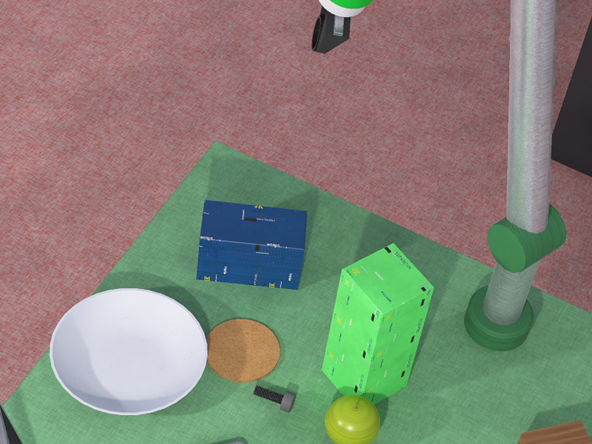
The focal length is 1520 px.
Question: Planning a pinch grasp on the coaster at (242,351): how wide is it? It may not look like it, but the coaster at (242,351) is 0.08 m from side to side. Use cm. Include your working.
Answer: Physical span = 8.0 cm (from the question)
Answer: 8.0 cm
